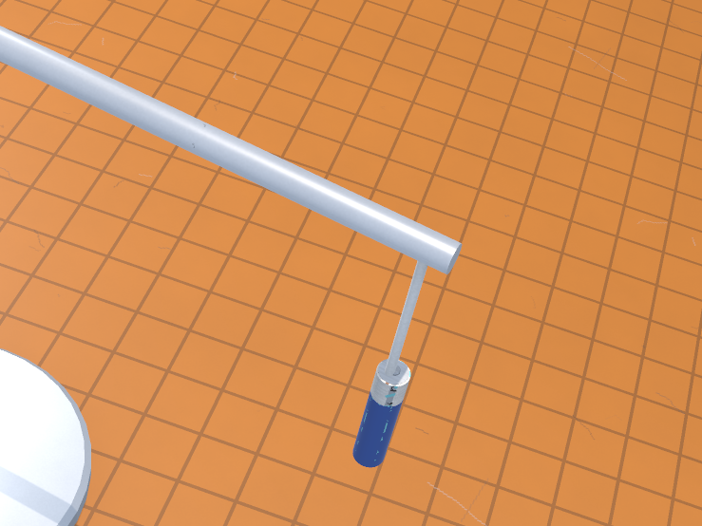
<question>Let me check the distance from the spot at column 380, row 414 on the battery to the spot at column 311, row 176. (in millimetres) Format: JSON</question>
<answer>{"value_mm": 85}</answer>
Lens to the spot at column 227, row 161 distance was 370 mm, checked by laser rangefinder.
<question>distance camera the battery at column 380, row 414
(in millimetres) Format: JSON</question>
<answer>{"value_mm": 409}</answer>
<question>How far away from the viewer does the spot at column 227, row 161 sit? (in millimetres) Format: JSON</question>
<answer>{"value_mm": 370}</answer>
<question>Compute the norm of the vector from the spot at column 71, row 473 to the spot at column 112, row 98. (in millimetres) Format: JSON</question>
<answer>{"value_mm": 248}</answer>
